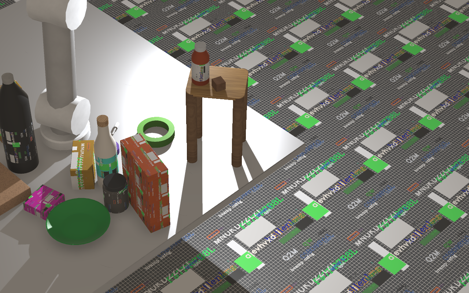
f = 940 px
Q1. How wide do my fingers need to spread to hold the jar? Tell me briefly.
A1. Close to 0.06 m.

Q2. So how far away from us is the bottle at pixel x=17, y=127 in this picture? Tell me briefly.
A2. Roughly 2.5 m.

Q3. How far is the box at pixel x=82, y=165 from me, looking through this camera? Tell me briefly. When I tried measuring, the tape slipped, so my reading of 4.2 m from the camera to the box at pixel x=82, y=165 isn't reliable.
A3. Depth: 2.54 m.

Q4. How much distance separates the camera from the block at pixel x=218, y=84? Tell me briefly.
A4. 2.49 m.

